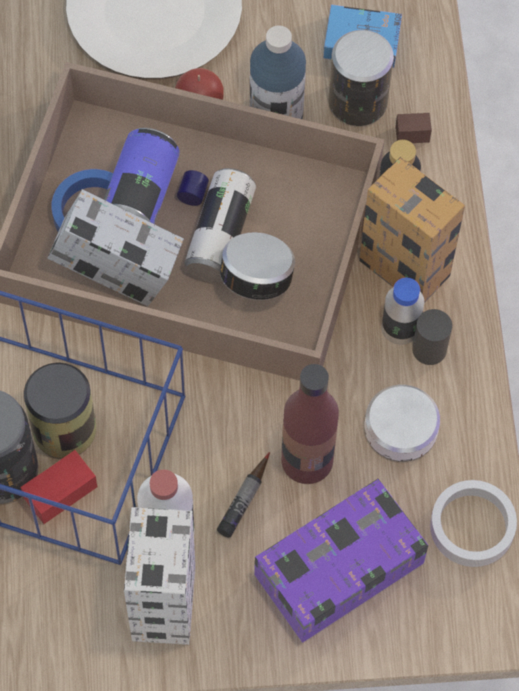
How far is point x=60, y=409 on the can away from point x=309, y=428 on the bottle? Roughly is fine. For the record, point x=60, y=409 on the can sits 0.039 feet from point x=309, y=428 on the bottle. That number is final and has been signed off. It looks closer to 1 foot, so I'd double-check that 0.039 feet.
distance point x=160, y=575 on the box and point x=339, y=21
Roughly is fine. 3 feet.
